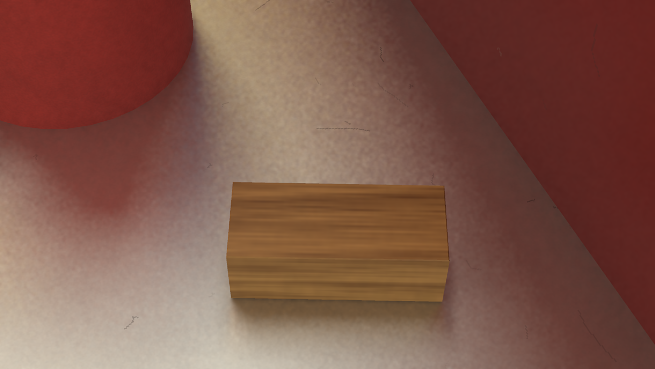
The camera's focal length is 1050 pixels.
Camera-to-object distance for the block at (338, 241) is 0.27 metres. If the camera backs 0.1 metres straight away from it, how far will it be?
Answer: 0.37 metres
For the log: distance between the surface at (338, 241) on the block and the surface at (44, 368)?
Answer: around 0.082 metres
